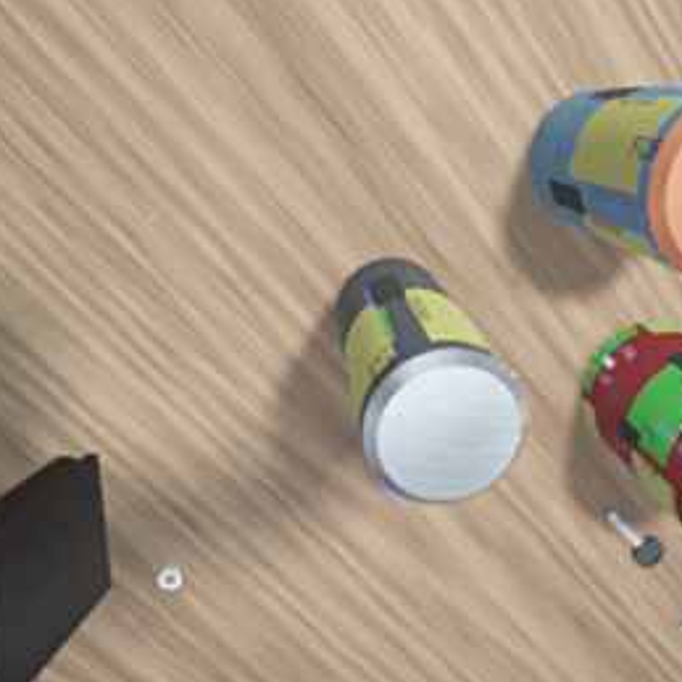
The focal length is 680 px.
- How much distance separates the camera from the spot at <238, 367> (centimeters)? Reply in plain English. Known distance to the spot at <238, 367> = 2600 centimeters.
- About 33.7 centimeters, going by the photo. Is 2600 centimeters a typo?
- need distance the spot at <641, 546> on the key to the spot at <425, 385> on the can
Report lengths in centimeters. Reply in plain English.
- approx 26.6 centimeters
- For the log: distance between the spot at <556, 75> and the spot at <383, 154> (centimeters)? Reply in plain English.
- 9 centimeters
